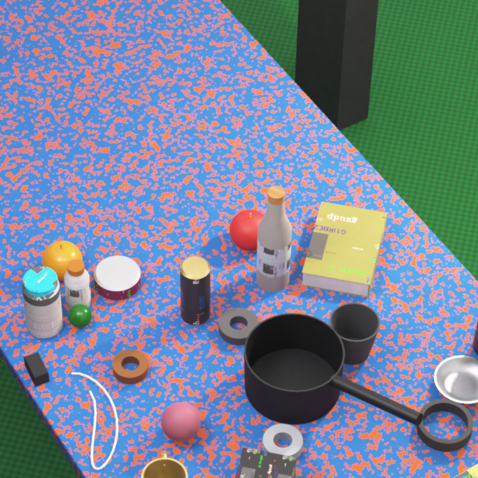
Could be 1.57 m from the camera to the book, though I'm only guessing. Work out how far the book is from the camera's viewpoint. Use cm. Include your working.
True size ≈ 12.6 cm
Endpoints: (310, 241), (378, 257)
Size in the image = sqrt((378 - 310)^2 + (257 - 241)^2) = 70 px
Focal length ≈ 1800 px
Depth = focal length * true size / size in the image = 1800 * 12.6 / 70 = 324.0 cm
